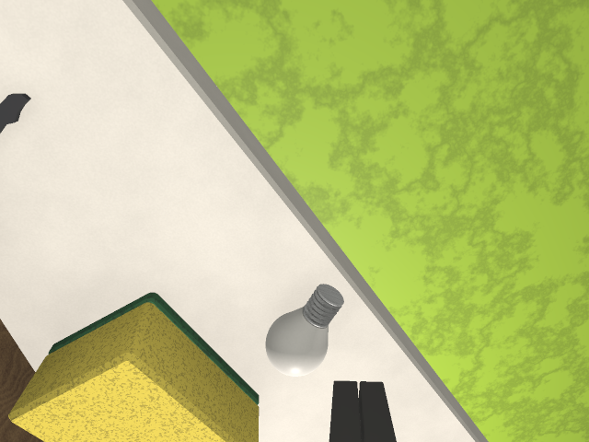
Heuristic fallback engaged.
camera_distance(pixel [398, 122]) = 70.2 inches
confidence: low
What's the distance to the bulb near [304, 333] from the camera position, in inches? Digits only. 6.6
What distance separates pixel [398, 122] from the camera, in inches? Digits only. 31.3
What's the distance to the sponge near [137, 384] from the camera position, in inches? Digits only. 6
